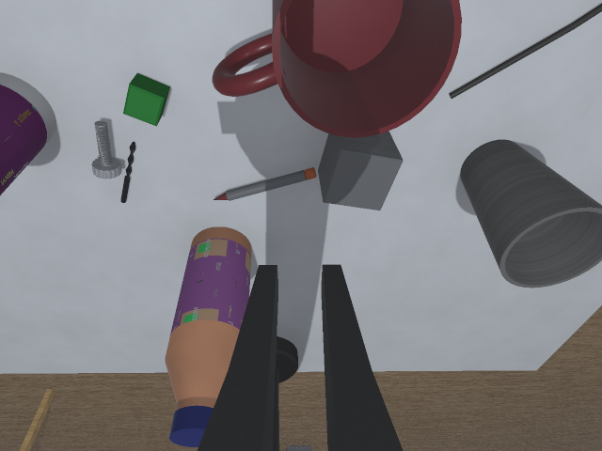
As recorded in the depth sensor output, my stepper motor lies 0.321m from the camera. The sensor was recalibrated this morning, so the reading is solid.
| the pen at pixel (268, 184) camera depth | 0.299m |
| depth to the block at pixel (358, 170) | 0.252m |
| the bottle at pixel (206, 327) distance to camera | 0.257m |
